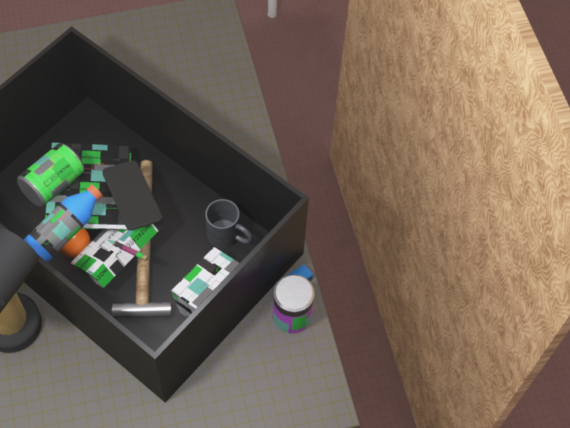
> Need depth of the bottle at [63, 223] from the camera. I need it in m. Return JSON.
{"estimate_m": 1.79}
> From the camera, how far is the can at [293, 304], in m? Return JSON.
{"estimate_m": 1.8}
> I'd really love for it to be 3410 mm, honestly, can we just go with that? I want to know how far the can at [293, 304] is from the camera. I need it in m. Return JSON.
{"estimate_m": 1.8}
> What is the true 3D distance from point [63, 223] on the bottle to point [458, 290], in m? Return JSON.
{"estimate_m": 0.81}
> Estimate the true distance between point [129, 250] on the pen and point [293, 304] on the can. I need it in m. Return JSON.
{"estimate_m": 0.32}
